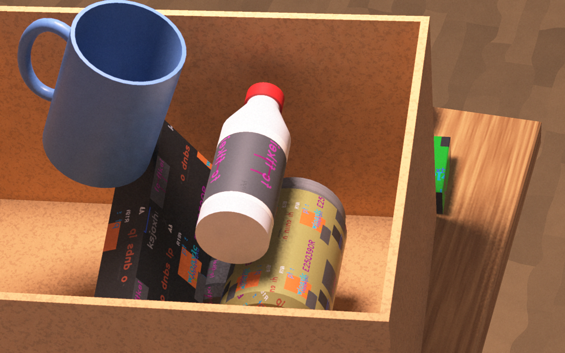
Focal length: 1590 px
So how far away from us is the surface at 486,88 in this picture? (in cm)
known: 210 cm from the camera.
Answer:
210 cm
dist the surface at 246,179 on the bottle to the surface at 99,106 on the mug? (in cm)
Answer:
9.7 cm
